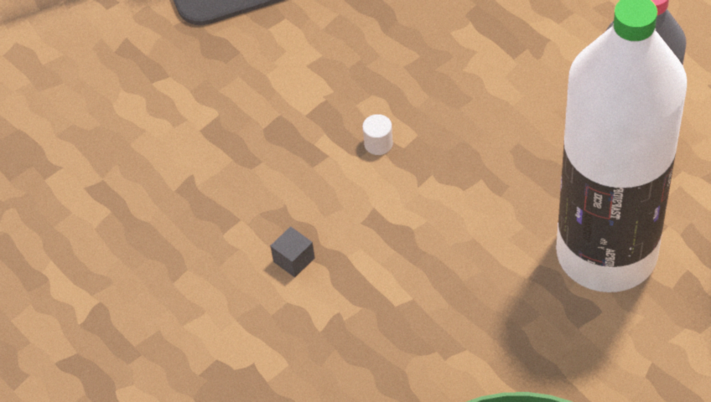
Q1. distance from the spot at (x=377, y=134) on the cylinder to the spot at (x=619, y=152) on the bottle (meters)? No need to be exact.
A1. 0.3

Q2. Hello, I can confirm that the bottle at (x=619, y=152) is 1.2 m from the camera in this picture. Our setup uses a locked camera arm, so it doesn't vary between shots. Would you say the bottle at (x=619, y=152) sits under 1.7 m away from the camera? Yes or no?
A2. Yes.

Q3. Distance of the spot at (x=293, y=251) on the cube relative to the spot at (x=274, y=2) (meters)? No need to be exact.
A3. 0.3

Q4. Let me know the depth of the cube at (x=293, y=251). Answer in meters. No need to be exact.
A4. 1.4

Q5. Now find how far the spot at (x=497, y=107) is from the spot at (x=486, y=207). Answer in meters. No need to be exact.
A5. 0.1

